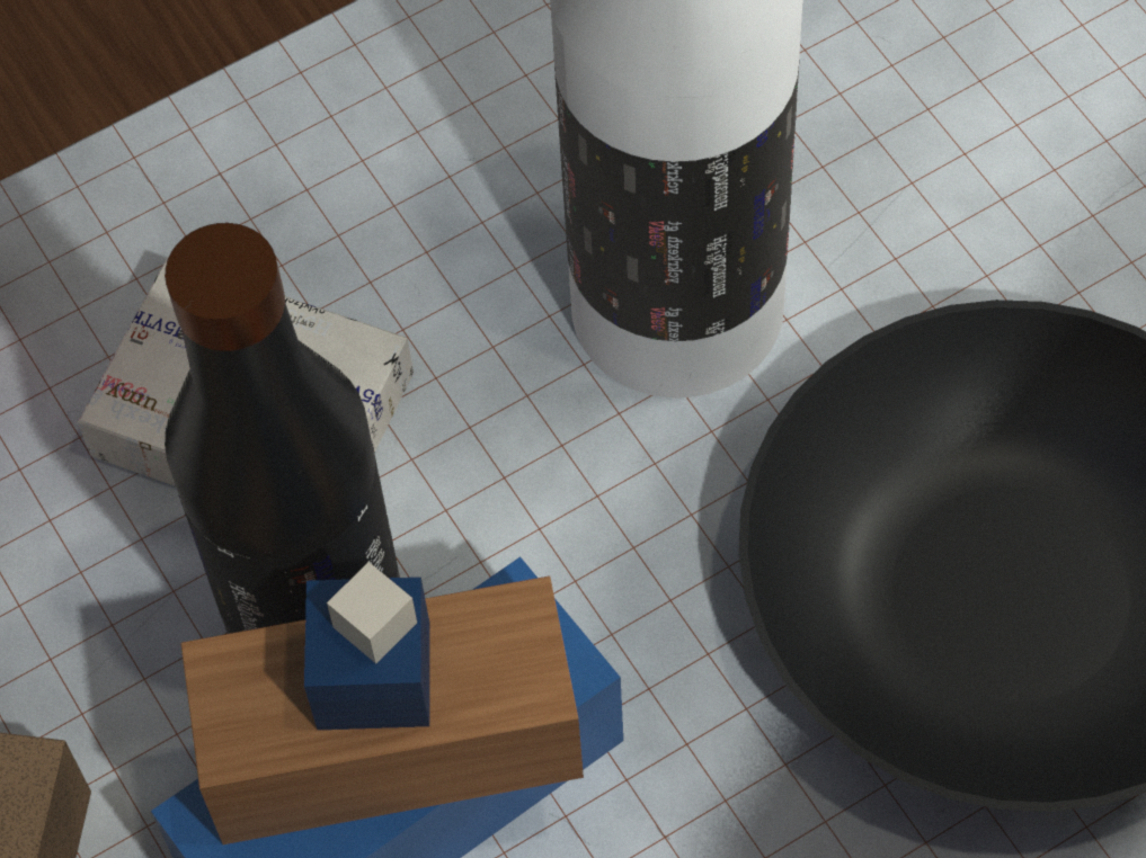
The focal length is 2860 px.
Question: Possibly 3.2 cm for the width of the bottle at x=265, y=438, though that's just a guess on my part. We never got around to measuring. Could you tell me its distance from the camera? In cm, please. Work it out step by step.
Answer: Real size: about 5.8 cm
Endpoints: (165, 452), (355, 389)
Apparent size = sqrt((355 - 165)^2 + (452 - 389)^2) = 200 px
Distance from the camera = focal length * real size / apparent size = 2860 * 5.8 / 200 = 82.9 cm
